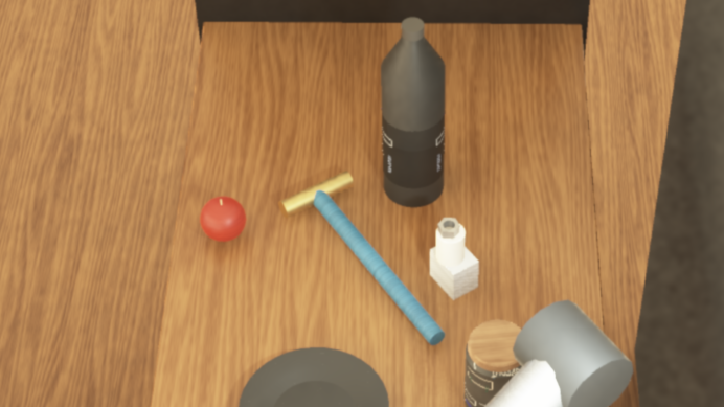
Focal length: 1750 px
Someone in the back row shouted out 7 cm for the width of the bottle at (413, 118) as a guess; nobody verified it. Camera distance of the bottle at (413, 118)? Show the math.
Actual span ≈ 8.5 cm
Edge pixels: (382, 112), (444, 112)
Span in the image = 444 - 382 = 62 px
Distance from the camera = focal length · actual span / span in the image = 1750 · 8.5 / 62 = 239.9 cm
